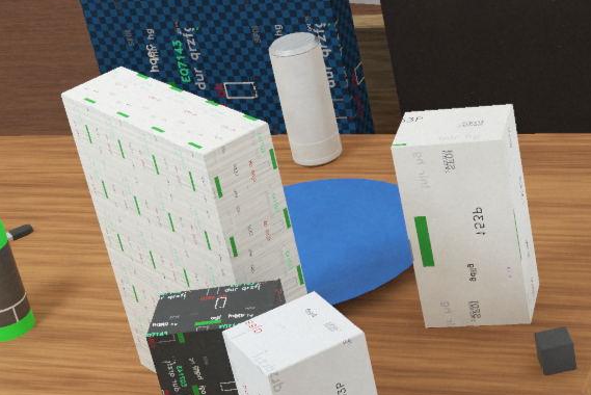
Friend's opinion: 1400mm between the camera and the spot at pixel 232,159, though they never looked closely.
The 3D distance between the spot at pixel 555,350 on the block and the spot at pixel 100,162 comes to 395mm.
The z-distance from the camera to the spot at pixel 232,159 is 1208mm.
